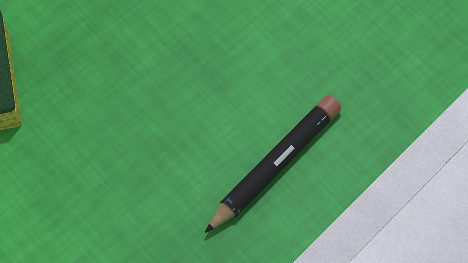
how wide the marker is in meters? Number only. 0.012
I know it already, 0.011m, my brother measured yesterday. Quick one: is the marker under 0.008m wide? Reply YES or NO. NO
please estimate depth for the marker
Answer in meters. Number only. 0.64
